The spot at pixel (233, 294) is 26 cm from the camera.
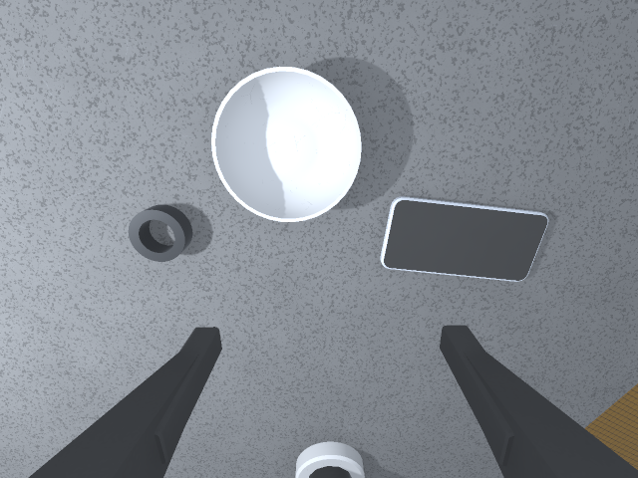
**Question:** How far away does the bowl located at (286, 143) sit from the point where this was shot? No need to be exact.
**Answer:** 22 cm

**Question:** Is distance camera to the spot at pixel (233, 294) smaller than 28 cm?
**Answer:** yes

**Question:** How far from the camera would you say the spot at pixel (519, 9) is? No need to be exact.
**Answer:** 19 cm

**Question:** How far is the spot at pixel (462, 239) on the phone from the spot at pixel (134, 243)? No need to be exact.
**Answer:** 25 cm

